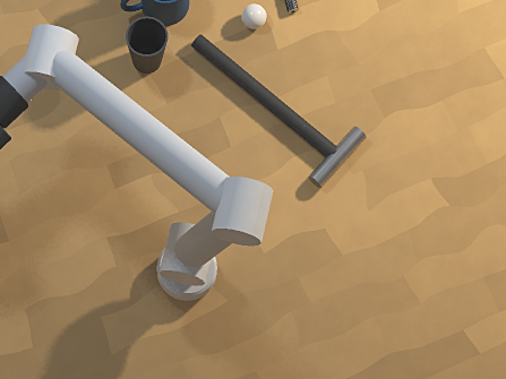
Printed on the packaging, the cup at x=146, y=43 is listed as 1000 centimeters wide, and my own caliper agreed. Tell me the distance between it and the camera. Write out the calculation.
1000 centimeters can't be right, so I'll go by the picture.
Real size: about 6.1 cm
Endpoints: (127, 45), (165, 45)
Apparent size = 165 - 127 = 38 px
Focal length: about 2270 px
Distance = focal length * real size / apparent size = 2270 * 6.1 / 38 = 364.4 cm
